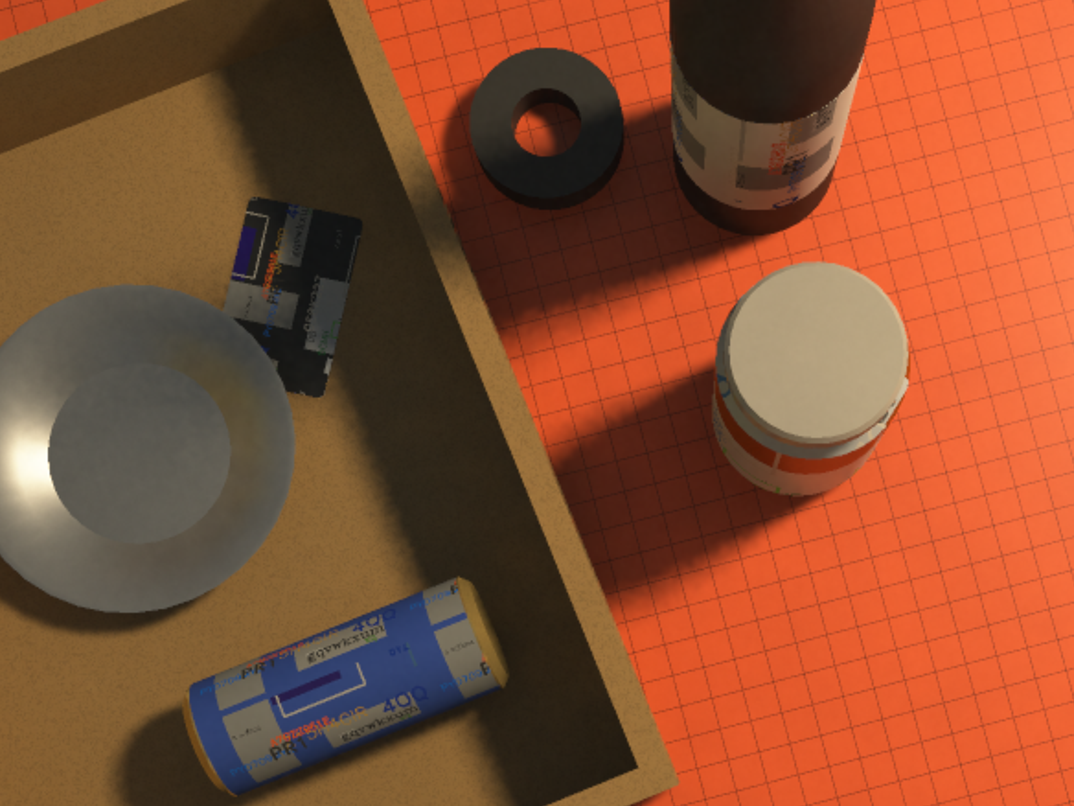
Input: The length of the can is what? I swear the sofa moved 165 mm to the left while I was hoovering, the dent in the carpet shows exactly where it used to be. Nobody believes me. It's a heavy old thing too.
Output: 136 mm
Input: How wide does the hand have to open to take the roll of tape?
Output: 70 mm
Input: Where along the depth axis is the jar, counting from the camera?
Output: 698 mm
